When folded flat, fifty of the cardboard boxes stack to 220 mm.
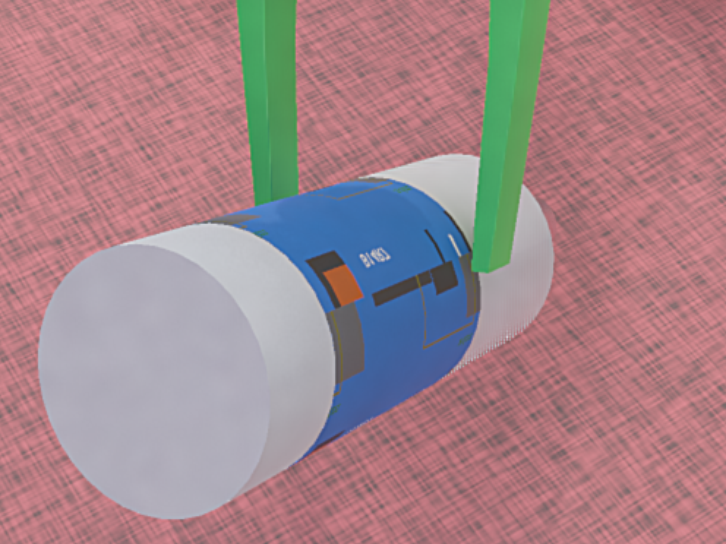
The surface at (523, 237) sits 634 mm from the camera.
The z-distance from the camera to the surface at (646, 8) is 904 mm.
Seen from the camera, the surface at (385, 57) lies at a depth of 871 mm.
